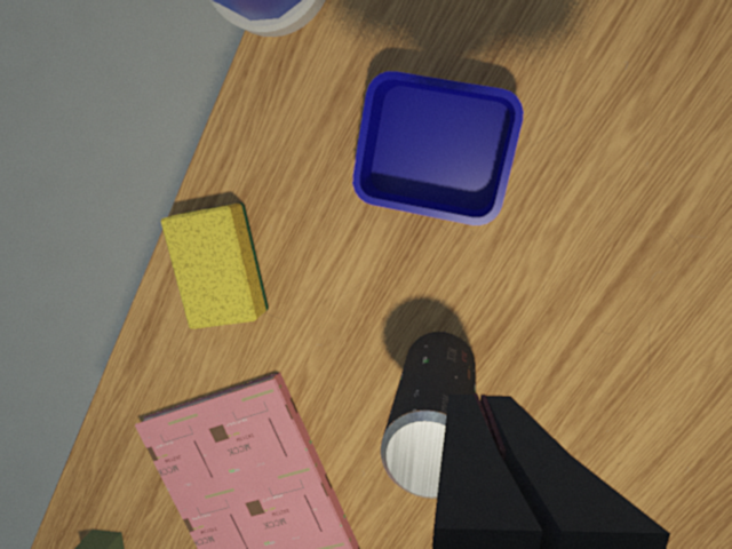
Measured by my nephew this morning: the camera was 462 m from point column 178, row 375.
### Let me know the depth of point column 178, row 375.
I think there's been a mix-up: it looks like 462 millimeters, not 462 m.

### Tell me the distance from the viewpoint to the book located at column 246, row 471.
About 455 millimeters

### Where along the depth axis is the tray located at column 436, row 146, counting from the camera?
About 374 millimeters

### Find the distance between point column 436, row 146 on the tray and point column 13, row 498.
About 1883 millimeters

